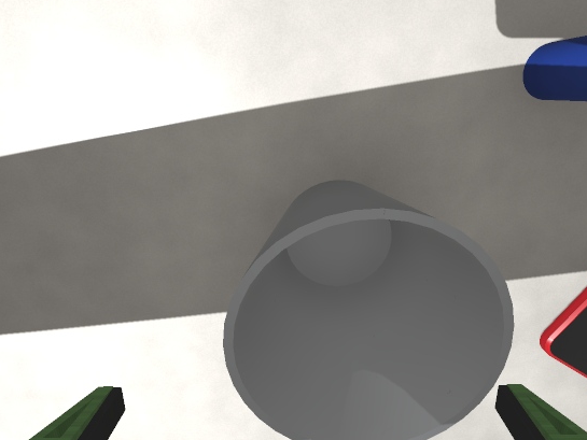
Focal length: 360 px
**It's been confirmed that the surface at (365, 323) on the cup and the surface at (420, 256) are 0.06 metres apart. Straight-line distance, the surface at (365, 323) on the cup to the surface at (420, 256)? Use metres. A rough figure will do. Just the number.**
0.06

